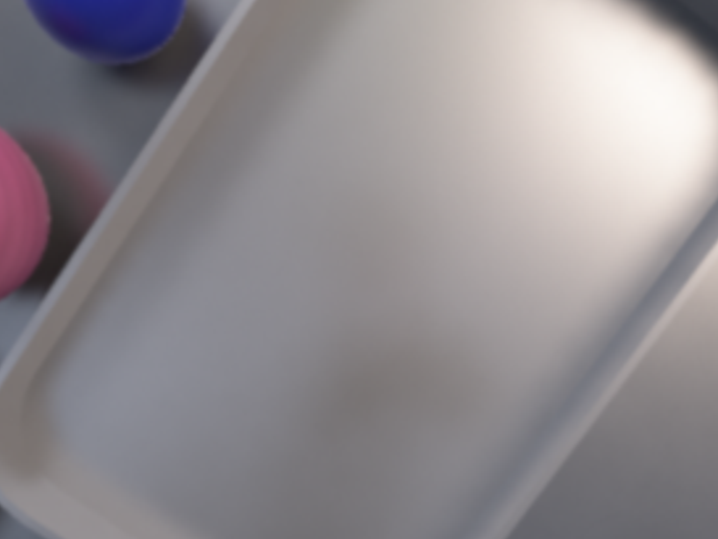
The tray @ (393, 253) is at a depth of 25 cm.
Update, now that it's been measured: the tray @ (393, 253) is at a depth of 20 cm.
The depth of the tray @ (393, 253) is 20 cm.
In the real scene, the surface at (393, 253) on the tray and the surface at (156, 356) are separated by 6 cm, point to point.
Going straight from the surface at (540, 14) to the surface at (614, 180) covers 4 cm.
